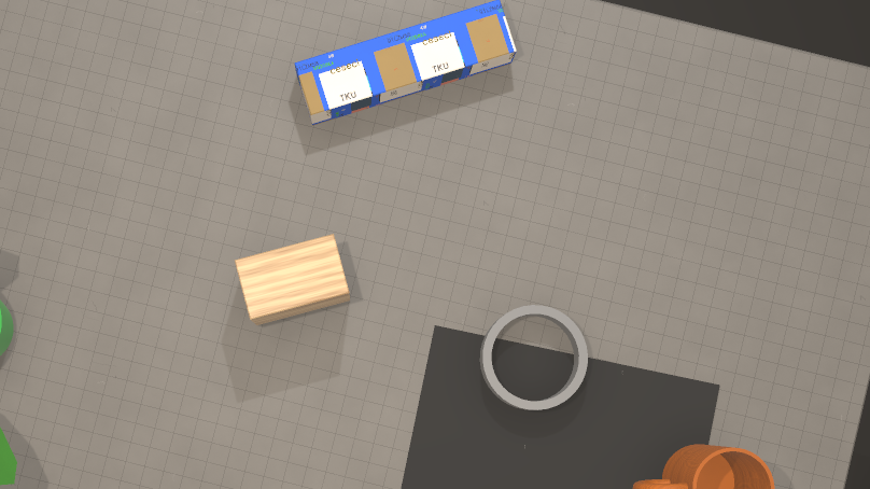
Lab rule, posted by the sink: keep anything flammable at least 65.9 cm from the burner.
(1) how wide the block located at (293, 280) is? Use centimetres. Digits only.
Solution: 5.7
